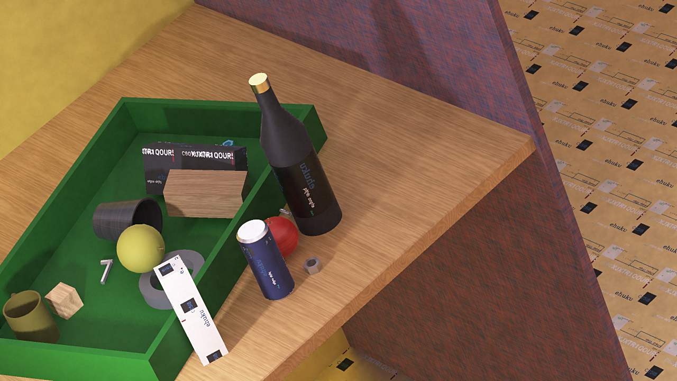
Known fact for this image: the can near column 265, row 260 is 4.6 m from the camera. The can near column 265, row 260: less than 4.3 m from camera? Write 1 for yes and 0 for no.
0
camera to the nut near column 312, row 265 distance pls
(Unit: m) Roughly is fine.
4.7
